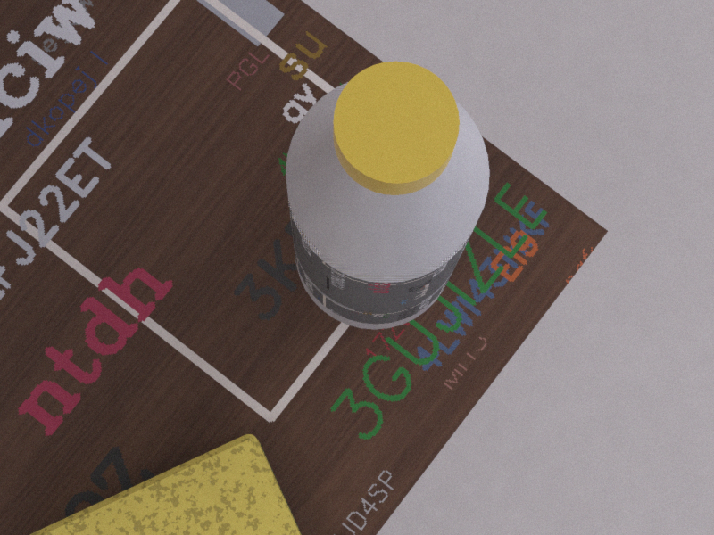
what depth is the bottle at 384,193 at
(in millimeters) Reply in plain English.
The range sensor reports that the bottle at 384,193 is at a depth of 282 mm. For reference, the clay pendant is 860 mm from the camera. That's given as 282 mm.
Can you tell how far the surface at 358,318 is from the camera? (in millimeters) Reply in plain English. That's 384 mm.
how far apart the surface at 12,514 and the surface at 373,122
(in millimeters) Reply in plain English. Straight line: 176 mm.
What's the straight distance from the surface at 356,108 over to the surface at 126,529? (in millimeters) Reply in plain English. I get 146 mm.
